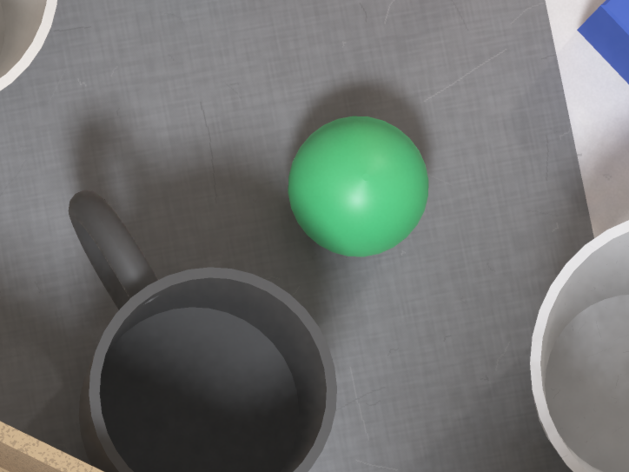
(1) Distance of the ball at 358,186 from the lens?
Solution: 1097 mm
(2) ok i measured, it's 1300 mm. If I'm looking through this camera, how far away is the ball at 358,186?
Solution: 1300 mm
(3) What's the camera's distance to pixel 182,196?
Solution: 1344 mm
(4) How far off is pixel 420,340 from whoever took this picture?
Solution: 1347 mm
